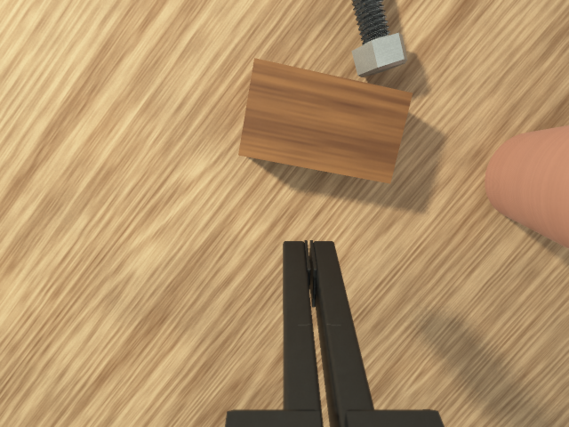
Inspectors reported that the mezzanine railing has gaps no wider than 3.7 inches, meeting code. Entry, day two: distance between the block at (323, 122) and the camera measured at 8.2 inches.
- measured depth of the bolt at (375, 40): 8.3 inches
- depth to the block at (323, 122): 8.2 inches
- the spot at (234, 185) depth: 9.8 inches
